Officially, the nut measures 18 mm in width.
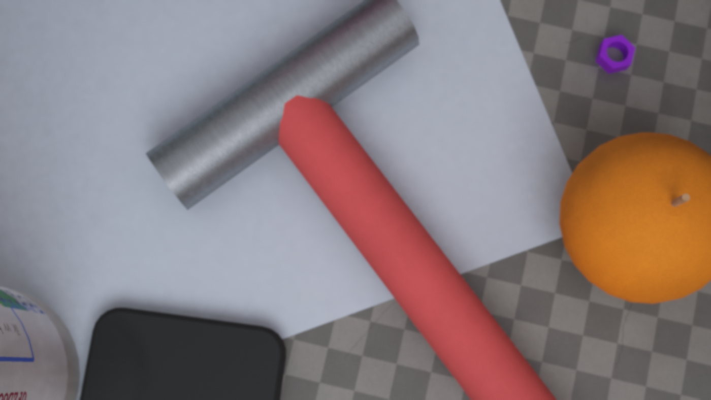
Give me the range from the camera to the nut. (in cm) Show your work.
Actual size ~ 1.8 cm (your figure)
Edge pixels: (602, 42), (628, 66)
Size in pixels = sqrt((628 - 602)**2 + (66 - 42)**2) = 35 px
Focal length ~ 890 px
Depth = focal length * actual size / size in pixels = 890 * 1.8 / 35 = 45.8 cm
